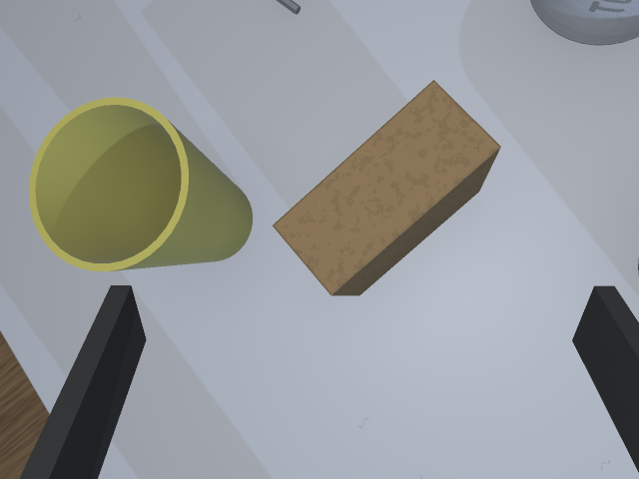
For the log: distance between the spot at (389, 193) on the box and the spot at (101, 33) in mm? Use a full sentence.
Taking depth into account, the spot at (389, 193) on the box and the spot at (101, 33) are 239 mm apart.

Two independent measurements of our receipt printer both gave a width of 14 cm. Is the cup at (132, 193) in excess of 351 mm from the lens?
no

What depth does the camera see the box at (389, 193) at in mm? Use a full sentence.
Measured from the camera, the box at (389, 193) is 200 mm away.

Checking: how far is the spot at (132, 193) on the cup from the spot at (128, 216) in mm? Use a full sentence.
Taking depth into account, the spot at (132, 193) on the cup and the spot at (128, 216) are 12 mm apart.

